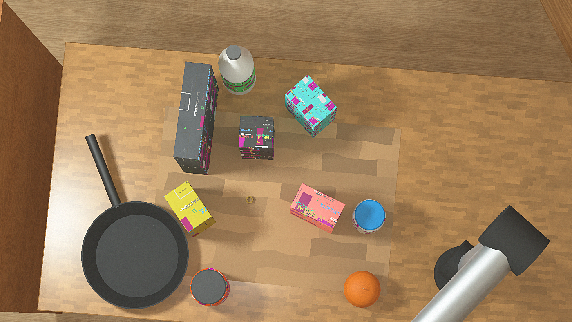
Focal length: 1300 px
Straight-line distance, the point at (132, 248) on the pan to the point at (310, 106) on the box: 52 cm.
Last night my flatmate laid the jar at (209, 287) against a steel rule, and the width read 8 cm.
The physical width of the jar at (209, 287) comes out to 8 cm.
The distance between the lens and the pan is 270 cm.
